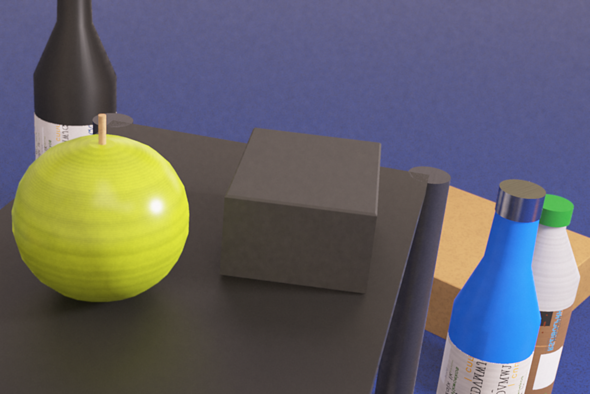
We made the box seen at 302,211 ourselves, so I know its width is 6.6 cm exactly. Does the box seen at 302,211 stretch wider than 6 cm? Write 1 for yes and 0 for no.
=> 1
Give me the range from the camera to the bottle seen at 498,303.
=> The depth is 73.9 cm.
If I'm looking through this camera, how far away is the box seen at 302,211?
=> 40.1 cm from the camera.
